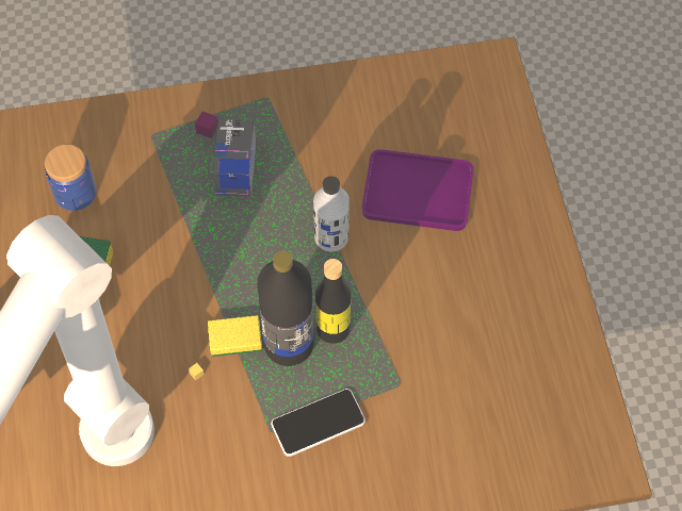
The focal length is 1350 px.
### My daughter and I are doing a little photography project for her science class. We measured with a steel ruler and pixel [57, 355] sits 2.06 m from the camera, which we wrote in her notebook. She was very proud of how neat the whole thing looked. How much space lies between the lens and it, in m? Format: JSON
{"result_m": 2.06}

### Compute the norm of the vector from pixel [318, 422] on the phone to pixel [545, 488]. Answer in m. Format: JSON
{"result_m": 0.35}

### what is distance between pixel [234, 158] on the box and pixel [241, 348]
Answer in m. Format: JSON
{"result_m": 0.32}

